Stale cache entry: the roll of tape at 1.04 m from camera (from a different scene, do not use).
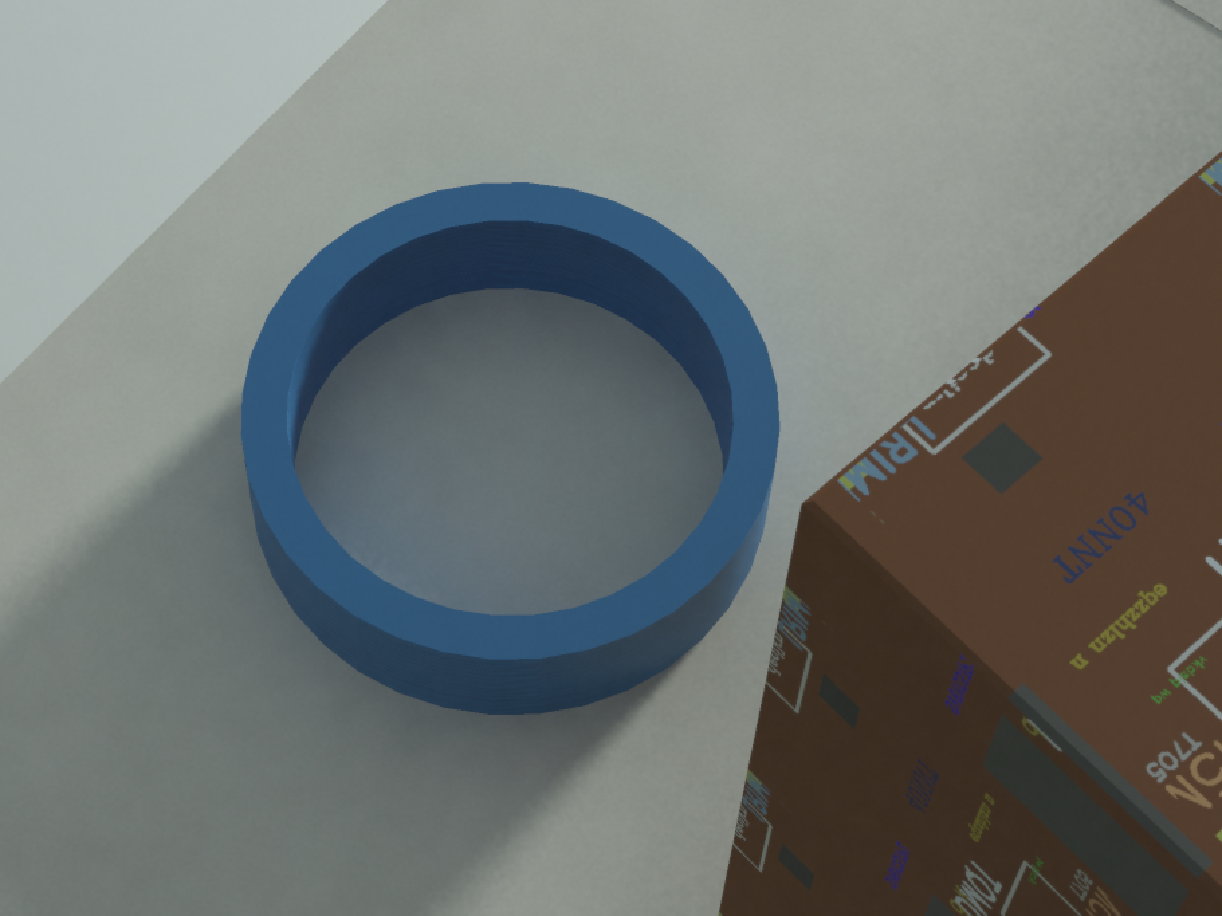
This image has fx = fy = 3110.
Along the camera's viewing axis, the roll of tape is 0.557 m out.
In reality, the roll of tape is 0.09 m wide.
